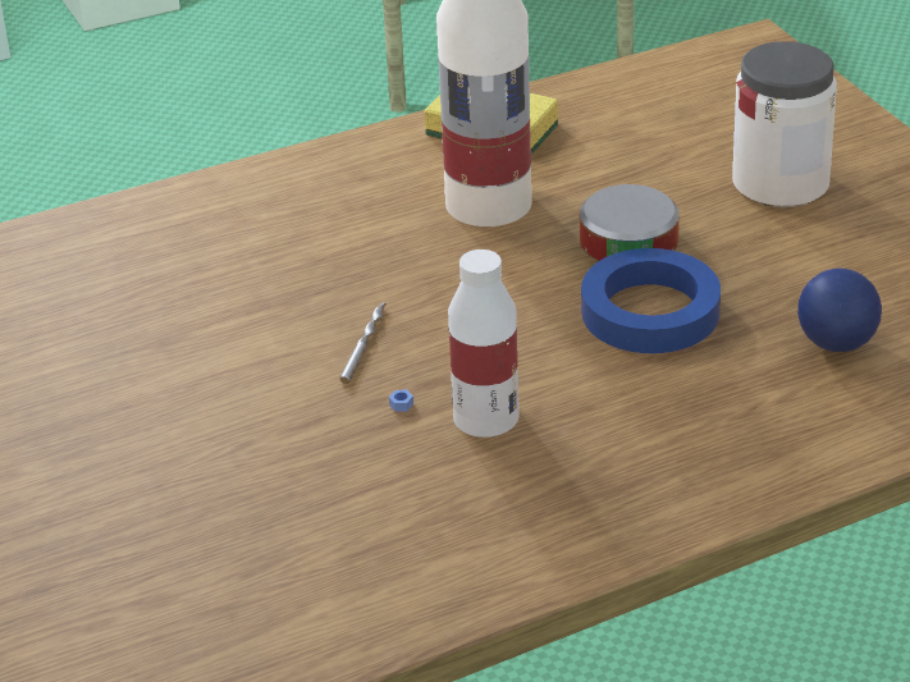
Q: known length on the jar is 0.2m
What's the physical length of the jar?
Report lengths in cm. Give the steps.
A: Physical span: about 20.0 cm (from the question)
No estimate is needed, so the answer is 20.0 cm.
